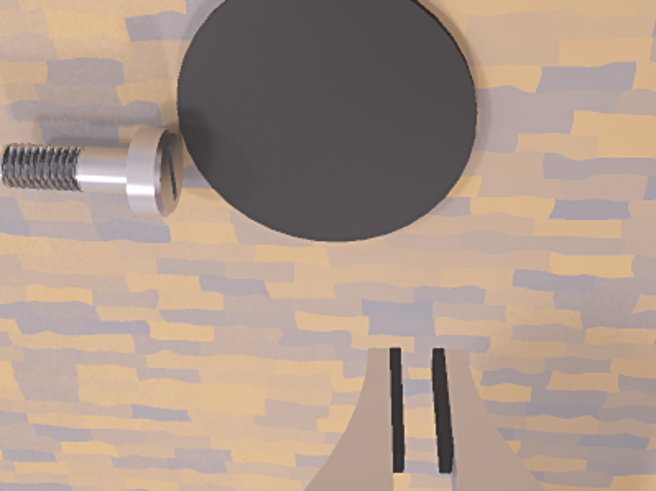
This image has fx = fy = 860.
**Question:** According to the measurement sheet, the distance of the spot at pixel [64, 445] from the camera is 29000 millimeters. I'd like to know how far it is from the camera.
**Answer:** It looks closer to 409 millimeters, so I'd double-check that 29000 millimeters.

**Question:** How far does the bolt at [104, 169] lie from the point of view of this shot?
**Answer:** 287 millimeters

